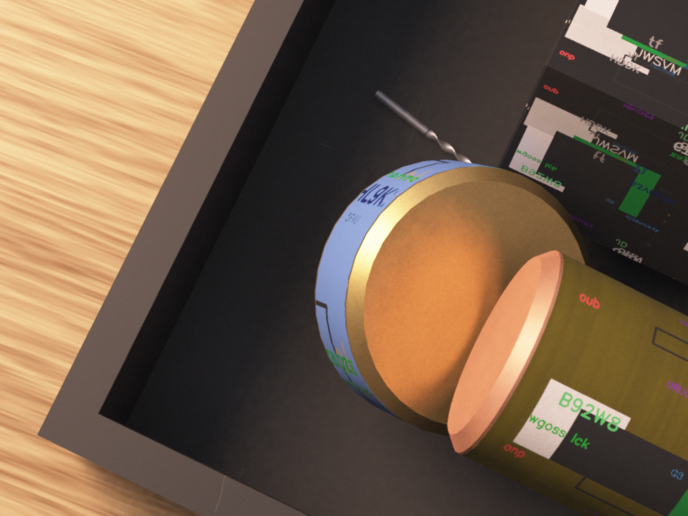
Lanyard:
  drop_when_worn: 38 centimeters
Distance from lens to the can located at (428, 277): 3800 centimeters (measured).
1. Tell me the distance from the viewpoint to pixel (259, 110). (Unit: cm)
62.1 centimeters.
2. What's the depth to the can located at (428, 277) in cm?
It looks closer to 58.8 centimeters, so I'd double-check that 3800 centimeters.
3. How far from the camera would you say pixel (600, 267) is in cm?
66.5 centimeters.
